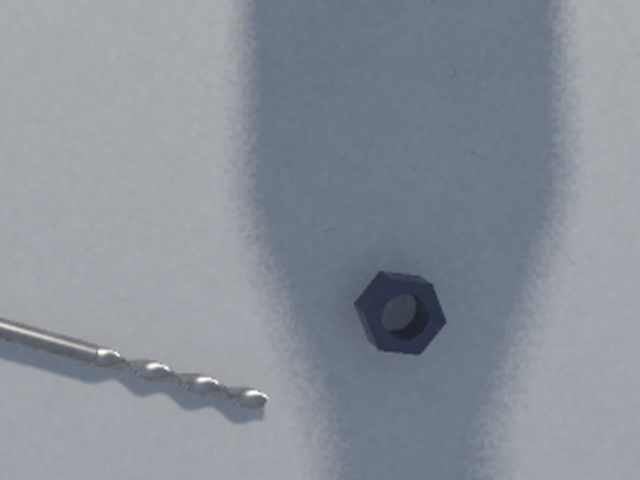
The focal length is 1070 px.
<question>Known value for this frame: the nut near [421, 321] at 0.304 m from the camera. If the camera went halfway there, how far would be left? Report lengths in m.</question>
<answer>0.152 m</answer>
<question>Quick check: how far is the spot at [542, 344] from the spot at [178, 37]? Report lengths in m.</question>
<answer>0.135 m</answer>
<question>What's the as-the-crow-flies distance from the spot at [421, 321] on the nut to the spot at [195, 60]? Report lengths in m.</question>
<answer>0.094 m</answer>
